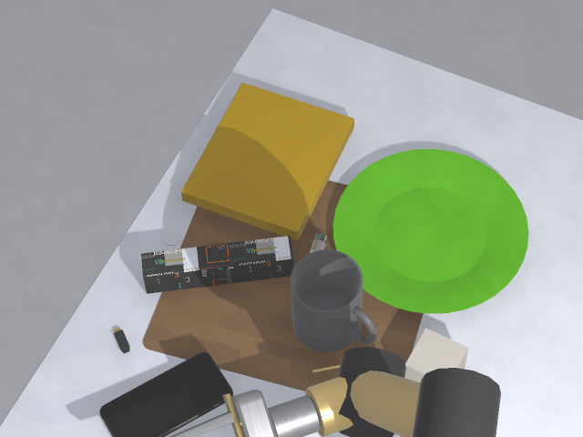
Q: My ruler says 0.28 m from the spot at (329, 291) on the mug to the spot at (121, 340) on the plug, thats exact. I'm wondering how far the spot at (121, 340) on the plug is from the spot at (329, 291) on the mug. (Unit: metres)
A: 0.28
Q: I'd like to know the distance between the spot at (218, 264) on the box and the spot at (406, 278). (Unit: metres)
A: 0.25
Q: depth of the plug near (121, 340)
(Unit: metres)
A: 1.87
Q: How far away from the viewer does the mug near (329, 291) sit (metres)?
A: 1.9
